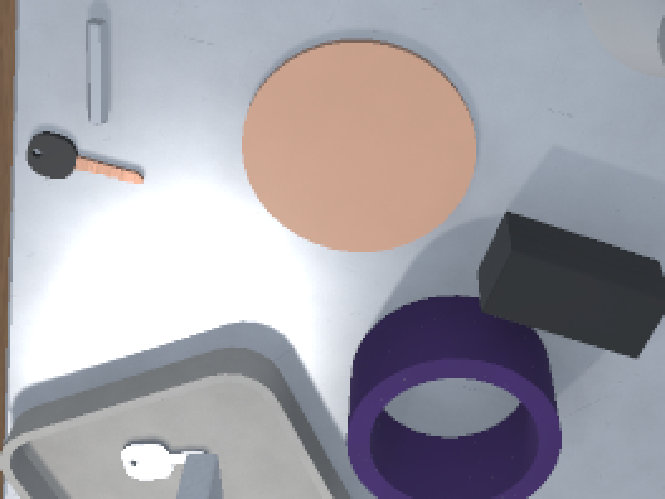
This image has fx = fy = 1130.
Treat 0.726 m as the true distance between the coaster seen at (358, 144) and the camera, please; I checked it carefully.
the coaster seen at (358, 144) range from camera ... 0.726 m.
